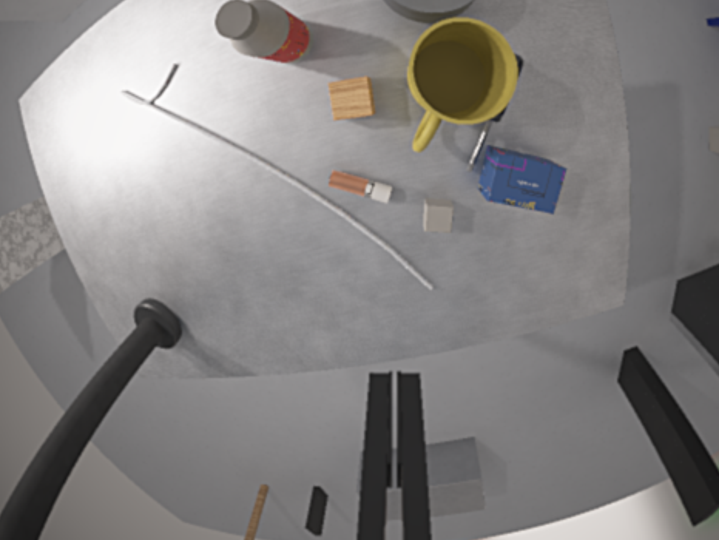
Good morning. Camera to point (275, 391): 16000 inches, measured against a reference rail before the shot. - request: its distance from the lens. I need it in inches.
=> About 77.9 inches, going by the photo. Is 16000 inches a typo?
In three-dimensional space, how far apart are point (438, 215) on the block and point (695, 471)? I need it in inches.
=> Roughly 68.8 inches in a straight line.
